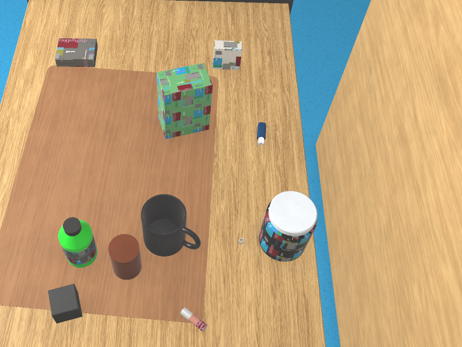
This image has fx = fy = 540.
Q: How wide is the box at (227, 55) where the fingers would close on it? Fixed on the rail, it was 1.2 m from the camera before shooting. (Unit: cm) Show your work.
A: Depth = 120.0 cm (given)
Edges: (214, 54), (240, 55)
Size in pixels = sqrt((240 - 214)^2 + (55 - 54)^2) = 26 px
True size = depth * size in pixels / focal length = 120.0 * 26 / 540 = 5.8 cm
